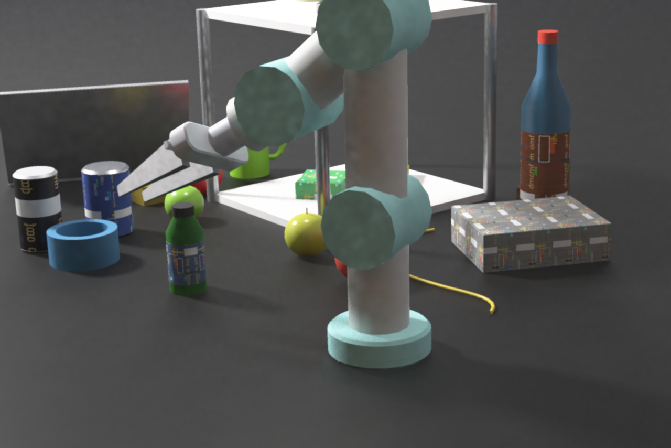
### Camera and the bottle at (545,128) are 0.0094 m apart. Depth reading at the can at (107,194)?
1.91 m

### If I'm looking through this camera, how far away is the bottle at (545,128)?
0.0094 m can't be right. It looks like about 1.88 m.

